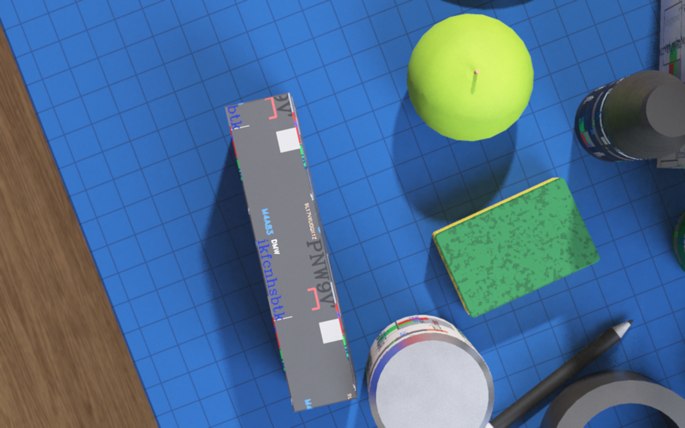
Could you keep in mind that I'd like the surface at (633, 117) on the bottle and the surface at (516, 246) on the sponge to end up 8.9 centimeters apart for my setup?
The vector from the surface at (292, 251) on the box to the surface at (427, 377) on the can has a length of 11 centimeters.
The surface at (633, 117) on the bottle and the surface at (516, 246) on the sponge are 13.7 centimeters apart.
